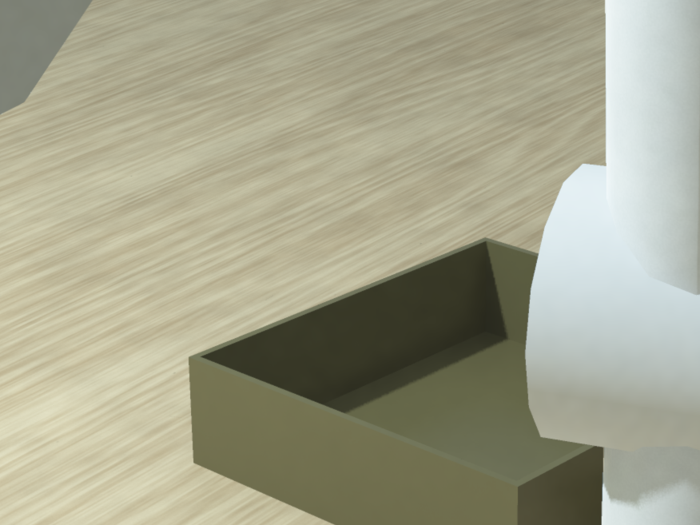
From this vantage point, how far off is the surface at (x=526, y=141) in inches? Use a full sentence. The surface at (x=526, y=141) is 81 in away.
The range from the camera to the surface at (x=526, y=141) is 81 in.
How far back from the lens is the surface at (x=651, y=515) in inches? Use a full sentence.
The surface at (x=651, y=515) is at a depth of 39.3 in.
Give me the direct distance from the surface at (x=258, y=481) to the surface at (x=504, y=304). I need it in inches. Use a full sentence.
Going straight from the surface at (x=258, y=481) to the surface at (x=504, y=304) covers 11.4 in.
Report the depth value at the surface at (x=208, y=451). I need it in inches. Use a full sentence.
The distance between the lens and the surface at (x=208, y=451) is 56 in.
